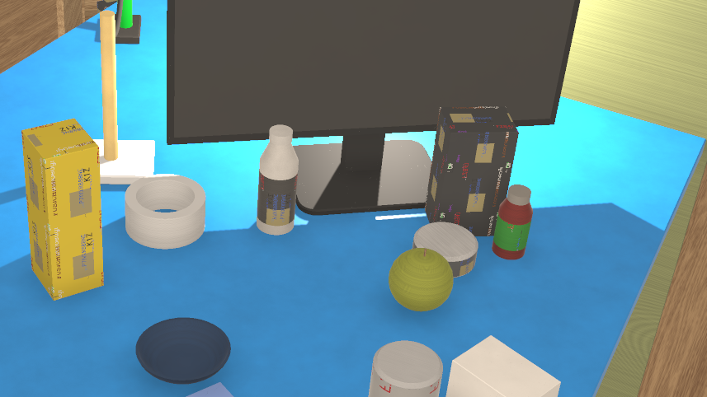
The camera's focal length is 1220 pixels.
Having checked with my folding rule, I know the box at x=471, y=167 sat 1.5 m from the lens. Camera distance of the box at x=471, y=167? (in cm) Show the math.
Distance ≈ 150.0 cm (your figure)
There's nothing to calculate: the depth is 150.0 cm.
